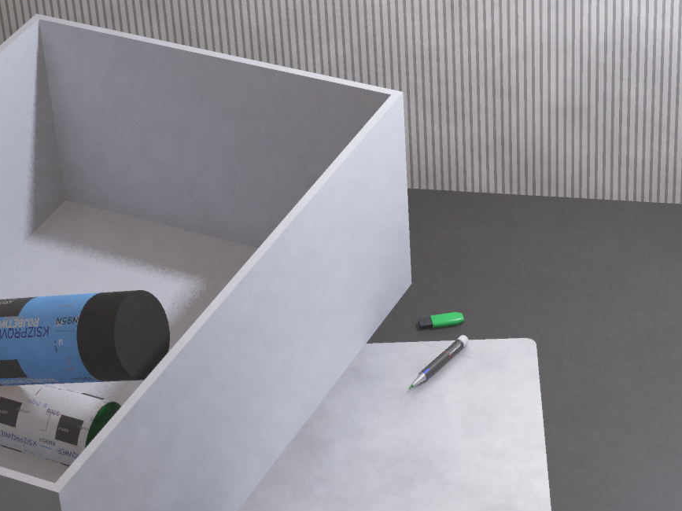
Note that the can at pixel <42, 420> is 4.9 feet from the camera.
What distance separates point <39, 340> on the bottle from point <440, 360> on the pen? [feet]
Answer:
0.9 feet.
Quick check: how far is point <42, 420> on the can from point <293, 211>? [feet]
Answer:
0.7 feet.
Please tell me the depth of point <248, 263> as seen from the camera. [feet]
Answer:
4.7 feet.
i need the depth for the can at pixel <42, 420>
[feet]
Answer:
4.9 feet.
